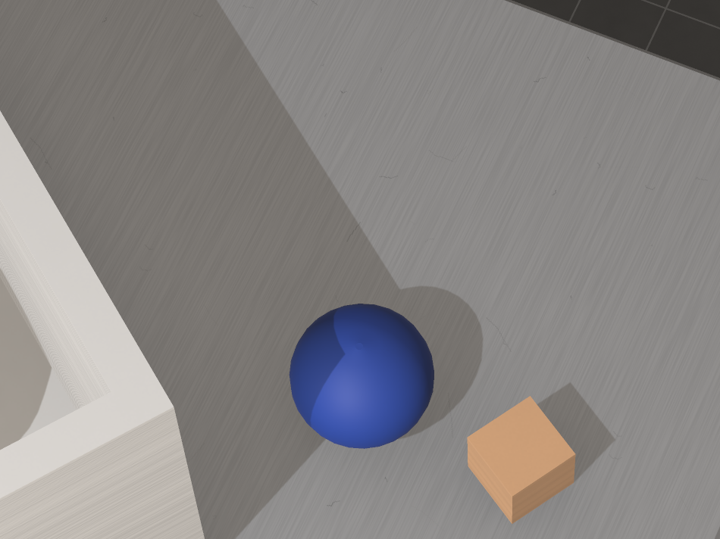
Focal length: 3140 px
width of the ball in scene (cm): 4.2
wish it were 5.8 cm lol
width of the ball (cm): 4.2
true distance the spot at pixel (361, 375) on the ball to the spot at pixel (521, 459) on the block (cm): 5.3
